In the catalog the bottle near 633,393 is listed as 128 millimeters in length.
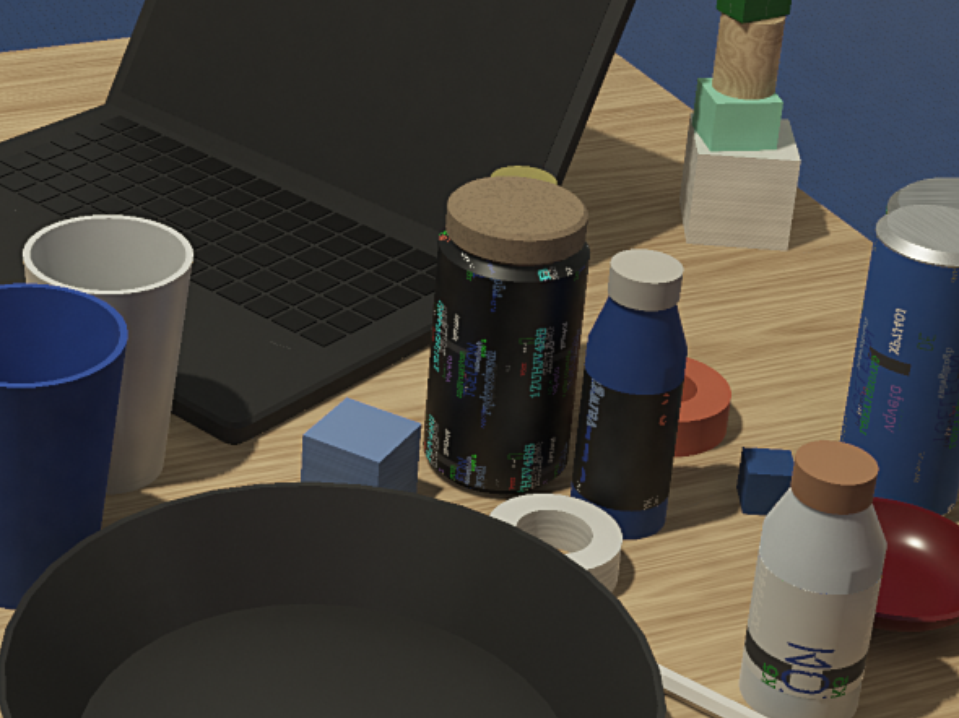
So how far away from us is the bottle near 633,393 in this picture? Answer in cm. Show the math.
Actual span = 12.8 cm (as stated)
Edge pixels: (616, 522), (648, 250)
Apparent span = √((648 − 616)² + (522 − 250)²) = 274 px
Focal length ≈ 2270 px
Depth = focal length × actual span / apparent span = 2270 × 12.8 / 274 = 106.0 cm
